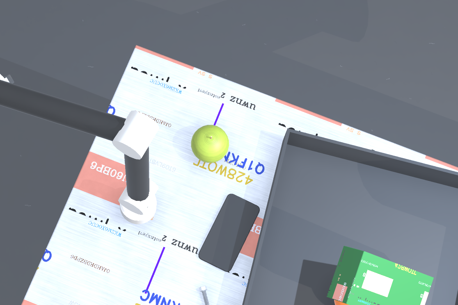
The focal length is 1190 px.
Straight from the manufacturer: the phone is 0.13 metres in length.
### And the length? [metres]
The overall length of the phone works out to 0.13 metres.

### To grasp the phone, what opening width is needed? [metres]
In reality, the phone is 0.06 metres wide.

